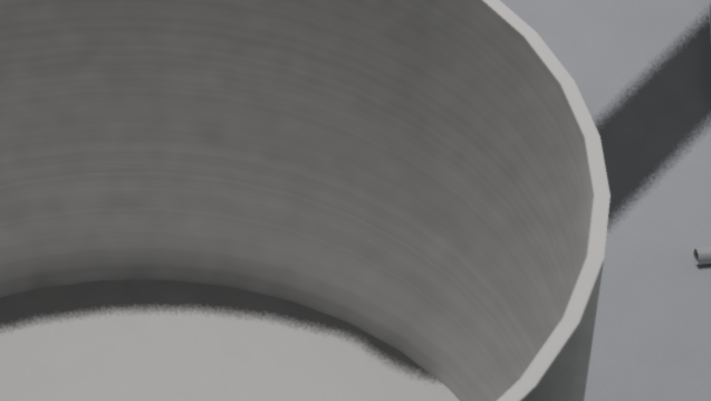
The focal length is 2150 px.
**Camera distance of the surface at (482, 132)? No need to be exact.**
Seen from the camera, the surface at (482, 132) lies at a depth of 18 inches.

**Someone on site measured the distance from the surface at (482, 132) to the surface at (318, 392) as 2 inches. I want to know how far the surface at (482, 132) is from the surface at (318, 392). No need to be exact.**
The Euclidean distance from the surface at (482, 132) to the surface at (318, 392) measures 2 inches.

